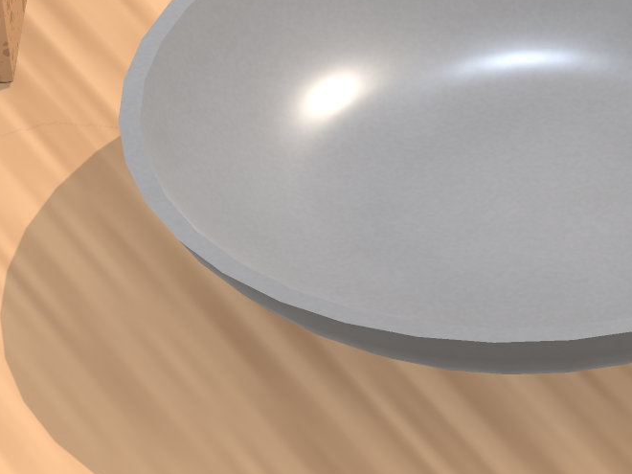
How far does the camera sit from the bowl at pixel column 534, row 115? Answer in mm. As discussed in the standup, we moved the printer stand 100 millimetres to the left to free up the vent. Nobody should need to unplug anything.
619 millimetres.
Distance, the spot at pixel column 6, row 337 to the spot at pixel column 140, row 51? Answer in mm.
46 millimetres.
